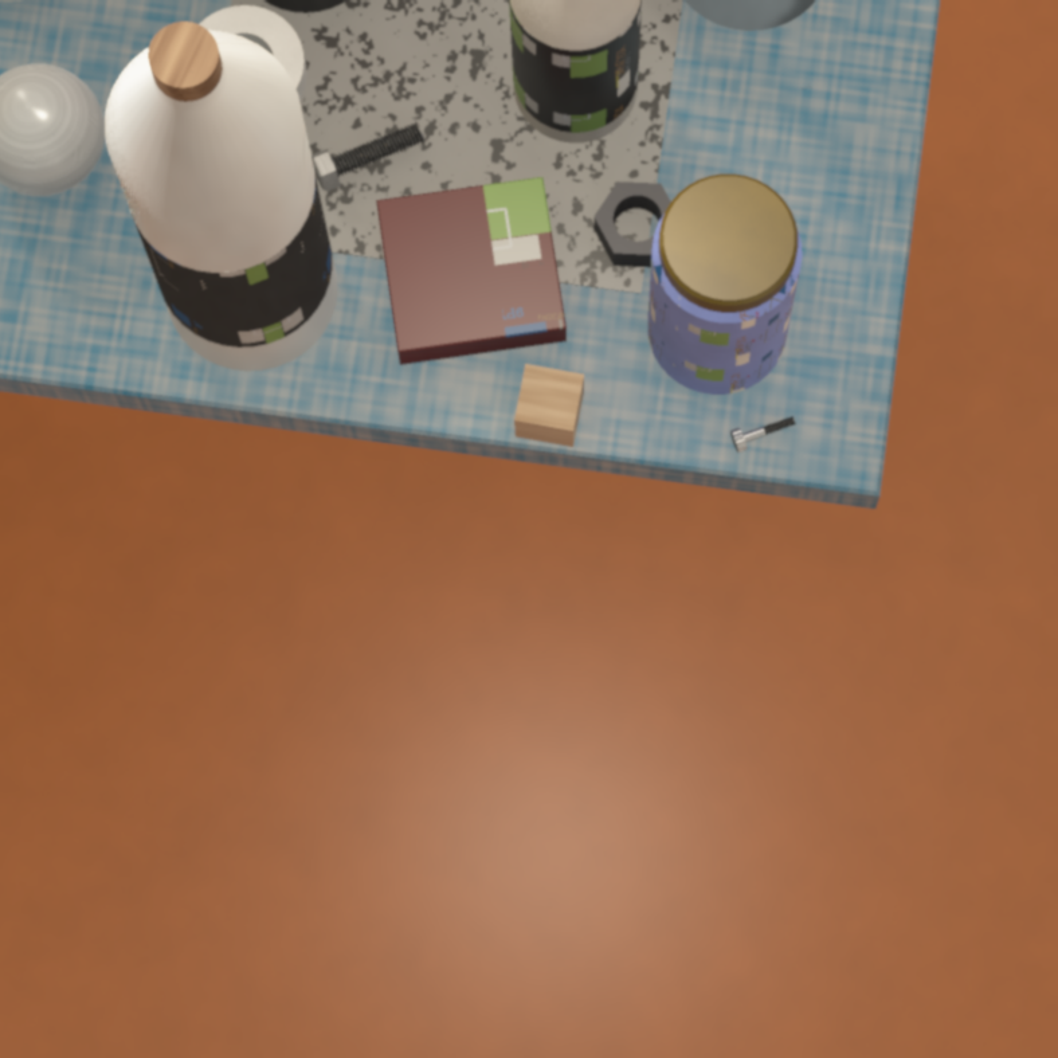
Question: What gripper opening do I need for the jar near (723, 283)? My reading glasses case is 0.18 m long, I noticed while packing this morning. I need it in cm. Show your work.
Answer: Distance ≈ 160.5 cm
Edge pixels: (652, 272), (793, 296)
Size in the image = √((793 - 652)² + (296 - 272)²) = 143 px
Focal length ≈ 3400 px
Real size = distance × size in the image / focal length = 160.5 × 143 / 3400 = 6.8 cm
